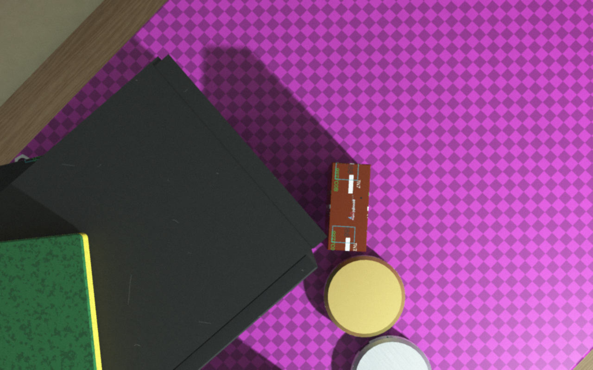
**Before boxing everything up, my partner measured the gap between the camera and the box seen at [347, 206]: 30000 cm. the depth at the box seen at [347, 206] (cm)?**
30000 cm can't be right. It looks like about 134 cm.

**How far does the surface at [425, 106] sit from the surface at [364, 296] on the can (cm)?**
about 21.4 cm

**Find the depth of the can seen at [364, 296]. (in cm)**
about 146.5 cm

